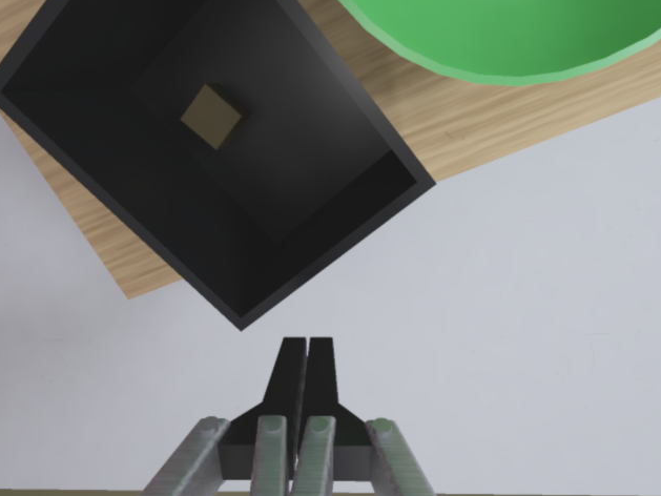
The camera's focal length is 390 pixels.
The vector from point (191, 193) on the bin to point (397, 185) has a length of 0.097 m.
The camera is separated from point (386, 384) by 0.263 m.
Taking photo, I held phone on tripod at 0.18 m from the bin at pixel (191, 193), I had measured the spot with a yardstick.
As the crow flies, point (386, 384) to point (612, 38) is 0.214 m.
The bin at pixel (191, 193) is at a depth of 0.18 m.
